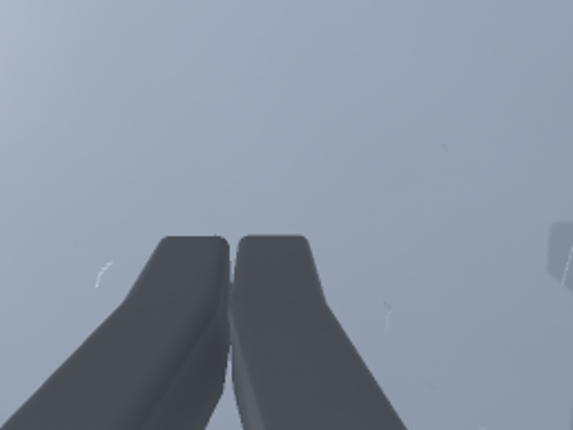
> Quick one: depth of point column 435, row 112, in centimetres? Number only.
24.7
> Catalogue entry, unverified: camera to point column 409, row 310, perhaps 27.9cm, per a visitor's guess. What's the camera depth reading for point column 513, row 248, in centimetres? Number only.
26.9
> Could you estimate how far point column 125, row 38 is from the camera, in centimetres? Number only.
23.6
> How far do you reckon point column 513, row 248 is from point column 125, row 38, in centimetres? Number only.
13.9
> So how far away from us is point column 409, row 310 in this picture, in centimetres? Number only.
28
